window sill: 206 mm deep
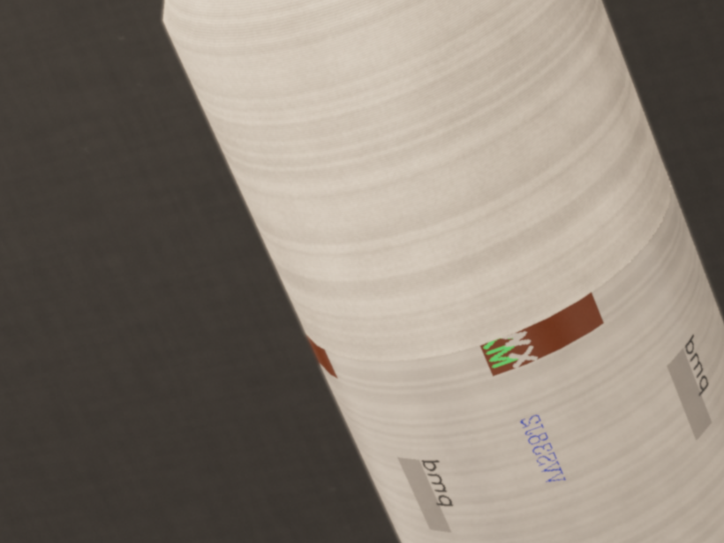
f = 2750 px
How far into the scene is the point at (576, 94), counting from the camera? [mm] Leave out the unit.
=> 567
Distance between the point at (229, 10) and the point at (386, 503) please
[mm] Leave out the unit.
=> 132
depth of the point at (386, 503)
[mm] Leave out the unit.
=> 626
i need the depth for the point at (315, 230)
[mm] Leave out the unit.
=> 573
